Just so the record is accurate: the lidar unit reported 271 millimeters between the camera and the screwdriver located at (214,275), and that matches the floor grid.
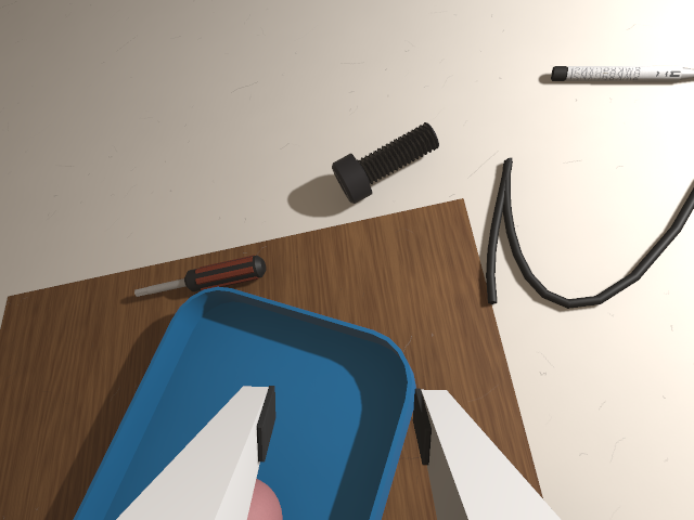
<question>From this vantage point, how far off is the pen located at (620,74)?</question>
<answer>273 millimeters</answer>
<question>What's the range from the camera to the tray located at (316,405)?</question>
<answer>238 millimeters</answer>
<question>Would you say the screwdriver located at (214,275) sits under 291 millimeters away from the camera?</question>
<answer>Yes</answer>
